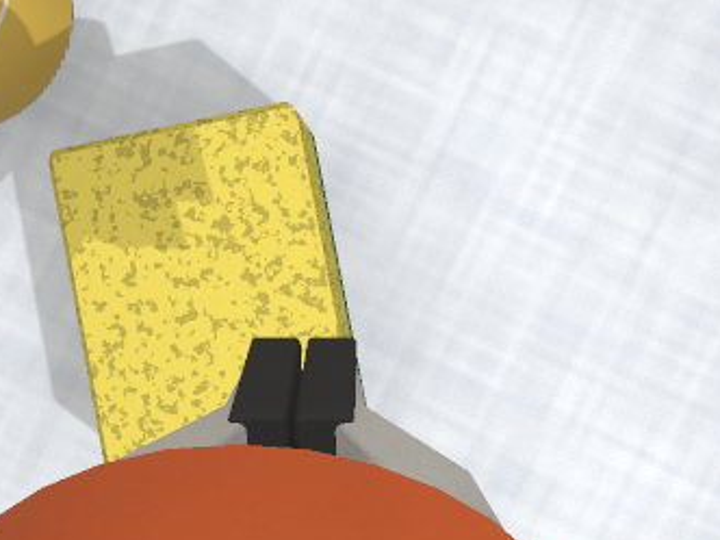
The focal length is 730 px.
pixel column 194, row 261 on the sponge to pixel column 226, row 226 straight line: 1.1 centimetres
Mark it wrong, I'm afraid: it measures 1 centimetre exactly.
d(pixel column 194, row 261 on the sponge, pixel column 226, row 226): 1 centimetre
